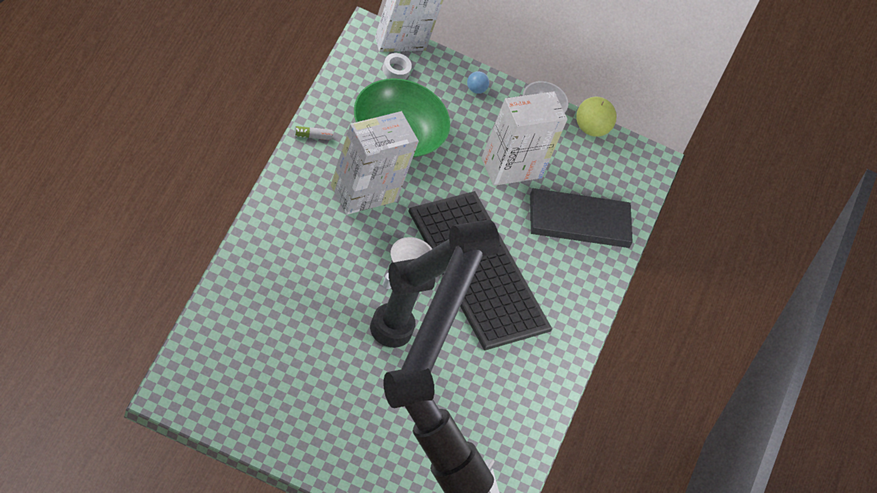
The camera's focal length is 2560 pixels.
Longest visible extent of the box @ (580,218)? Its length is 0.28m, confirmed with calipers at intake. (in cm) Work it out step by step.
Physical size = 28.0 cm, as given
There's nothing to calculate: the length is 28.0 cm.
